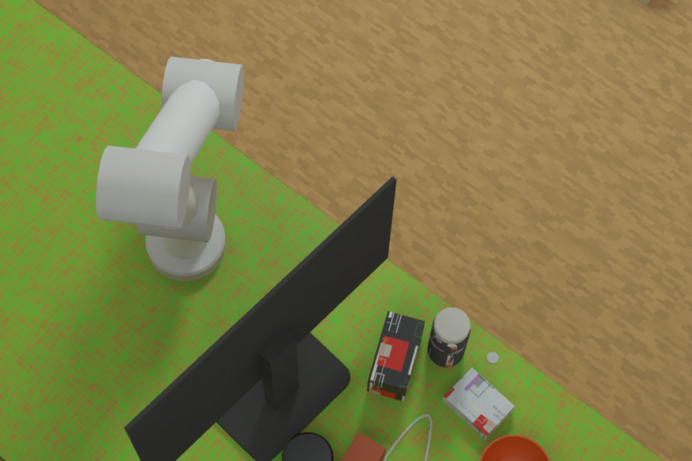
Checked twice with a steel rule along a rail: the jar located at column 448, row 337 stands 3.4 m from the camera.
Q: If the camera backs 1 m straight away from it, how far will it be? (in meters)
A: 4.4 m
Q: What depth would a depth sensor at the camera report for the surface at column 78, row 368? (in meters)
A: 3.57 m
